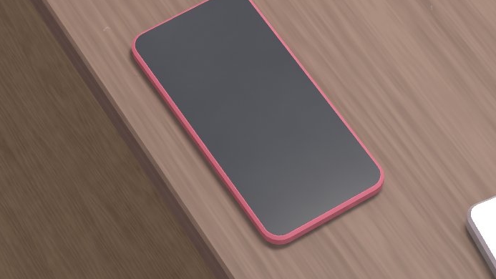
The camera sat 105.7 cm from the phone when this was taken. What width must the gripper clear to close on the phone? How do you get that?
Depth = 105.7 cm (from the question)
Edge pixels: (202, 153), (310, 76)
Size in the image = √((310 - 202)² + (153 - 76)²) = 133 px
Focal length ≈ 1880 px
True size = depth · size in the image / focal length = 105.7 · 133 / 1880 = 7.5 cm
